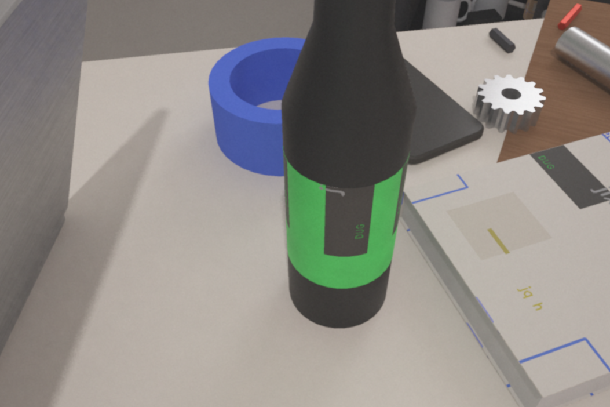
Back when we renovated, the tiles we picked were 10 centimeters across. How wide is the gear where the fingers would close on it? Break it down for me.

Distance from the camera ≈ 46.4 cm
Edges: (477, 92), (539, 114)
Size in pixels = √((539 − 477)² + (114 − 92)²) = 66 px
Focal length ≈ 600 px
Real size = distance from the camera × size in pixels ÷ focal length = 46.4 × 66 ÷ 600 = 5.1 cm
